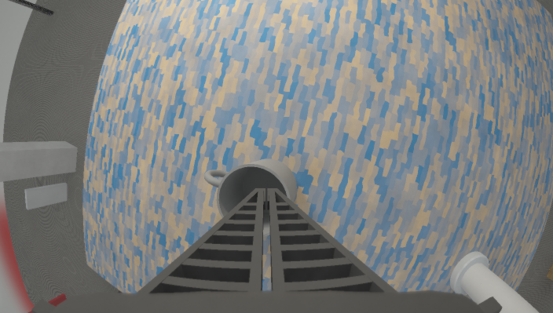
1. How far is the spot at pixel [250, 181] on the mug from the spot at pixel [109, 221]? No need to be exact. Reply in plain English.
approx 36 centimeters
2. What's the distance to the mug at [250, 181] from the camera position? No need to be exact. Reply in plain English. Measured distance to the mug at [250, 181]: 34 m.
It looks closer to 34 centimeters, so I'd double-check that 34 m.
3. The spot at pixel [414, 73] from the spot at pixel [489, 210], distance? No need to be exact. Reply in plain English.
Roughly 29 centimeters.
